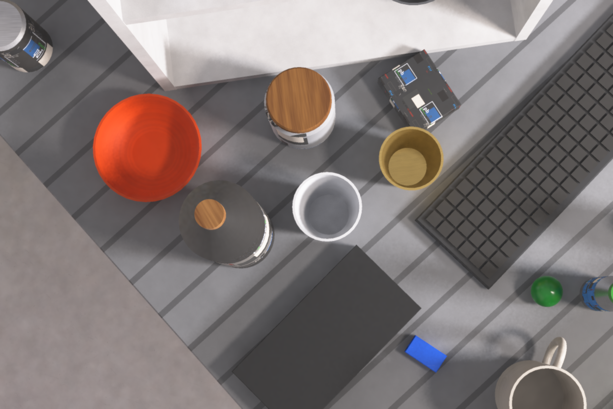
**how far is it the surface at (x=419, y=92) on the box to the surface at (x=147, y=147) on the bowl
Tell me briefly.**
Estimated: 36.6 cm.

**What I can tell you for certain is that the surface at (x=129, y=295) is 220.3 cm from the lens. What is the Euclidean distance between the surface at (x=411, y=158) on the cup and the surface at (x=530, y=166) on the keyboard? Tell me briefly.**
It comes to 15.4 cm.

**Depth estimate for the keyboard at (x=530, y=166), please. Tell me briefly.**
That's 129.3 cm.

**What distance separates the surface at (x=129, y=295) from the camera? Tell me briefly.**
That's given as 220.3 cm.

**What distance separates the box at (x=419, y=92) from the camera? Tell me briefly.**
The camera is 129.6 cm from the box at (x=419, y=92).

